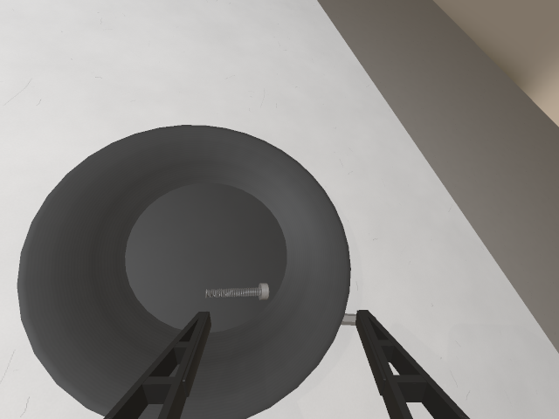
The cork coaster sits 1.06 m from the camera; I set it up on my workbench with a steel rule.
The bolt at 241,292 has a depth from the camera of 0.15 m.
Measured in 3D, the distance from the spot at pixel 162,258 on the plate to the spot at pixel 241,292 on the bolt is 0.05 m.
